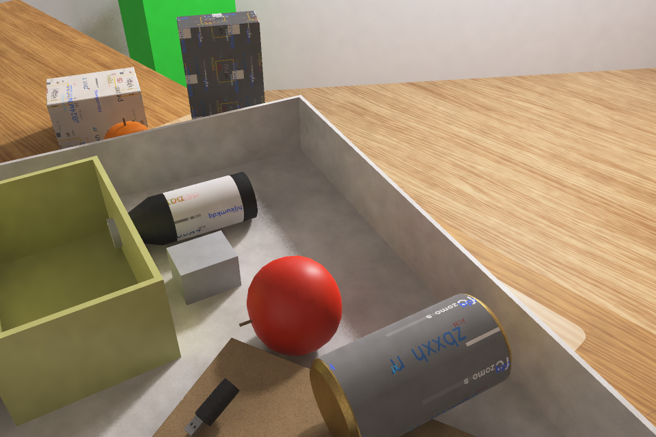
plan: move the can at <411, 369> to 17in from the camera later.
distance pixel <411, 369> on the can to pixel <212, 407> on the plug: 5.4in
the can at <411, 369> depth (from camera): 14.5in
